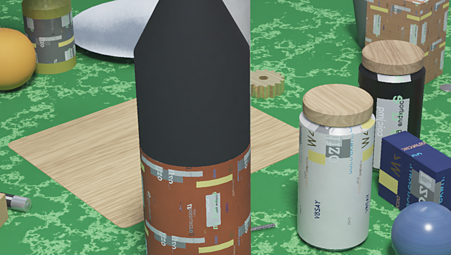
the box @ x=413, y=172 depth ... 93.5 cm.
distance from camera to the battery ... 97.3 cm.
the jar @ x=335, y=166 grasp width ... 6.6 cm.
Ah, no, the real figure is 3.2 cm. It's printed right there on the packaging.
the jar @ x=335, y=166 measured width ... 3.2 cm.
